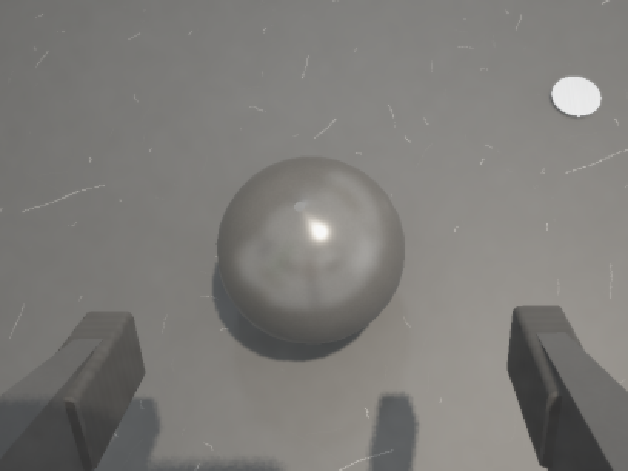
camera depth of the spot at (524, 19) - 29 centimetres
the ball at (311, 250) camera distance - 18 centimetres
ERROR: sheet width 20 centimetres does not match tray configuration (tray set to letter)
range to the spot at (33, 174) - 29 centimetres
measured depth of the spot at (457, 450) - 21 centimetres
